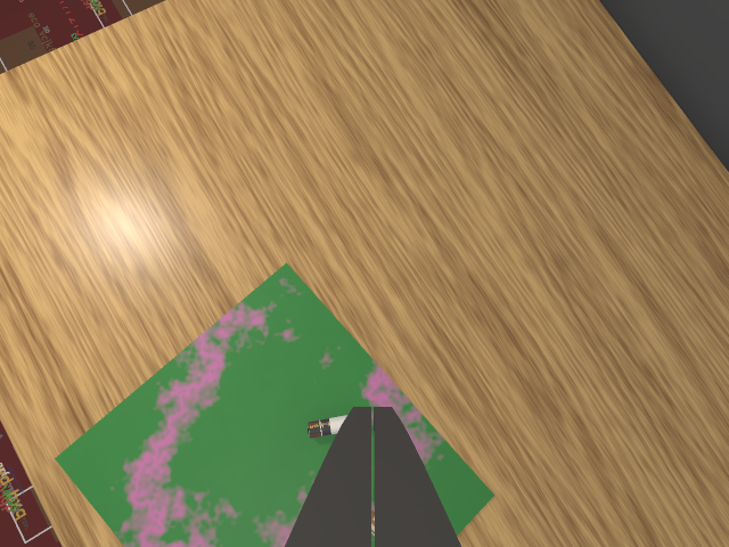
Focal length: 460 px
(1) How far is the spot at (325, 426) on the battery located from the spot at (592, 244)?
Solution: 32.7 centimetres.
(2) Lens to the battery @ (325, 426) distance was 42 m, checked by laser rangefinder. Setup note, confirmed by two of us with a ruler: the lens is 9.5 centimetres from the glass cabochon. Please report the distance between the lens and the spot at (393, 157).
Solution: 48.5 centimetres.
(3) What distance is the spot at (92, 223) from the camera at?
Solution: 44.8 centimetres.
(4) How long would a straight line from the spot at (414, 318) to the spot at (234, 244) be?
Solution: 19.1 centimetres.
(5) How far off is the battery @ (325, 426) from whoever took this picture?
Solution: It looks closer to 41.5 centimetres, so I'd double-check that 42 m.
